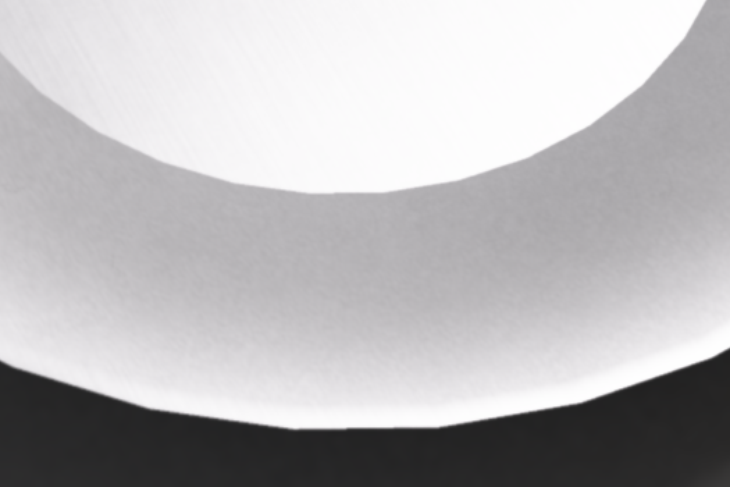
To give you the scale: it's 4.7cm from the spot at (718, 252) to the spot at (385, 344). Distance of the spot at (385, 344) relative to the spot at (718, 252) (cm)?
4.7cm.
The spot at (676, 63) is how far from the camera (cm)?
46.2cm.
